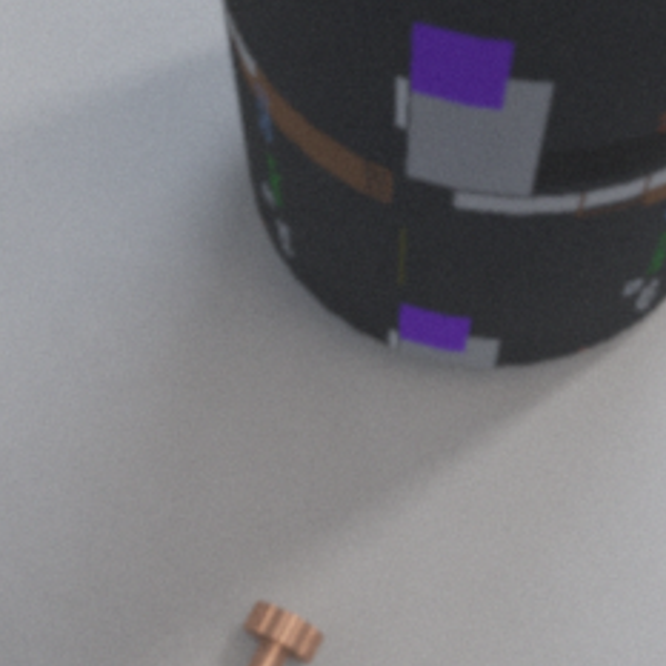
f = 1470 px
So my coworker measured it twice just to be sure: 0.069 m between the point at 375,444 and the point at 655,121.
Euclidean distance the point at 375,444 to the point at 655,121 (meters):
0.069
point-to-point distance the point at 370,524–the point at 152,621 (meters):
0.03
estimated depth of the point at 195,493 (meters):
0.192
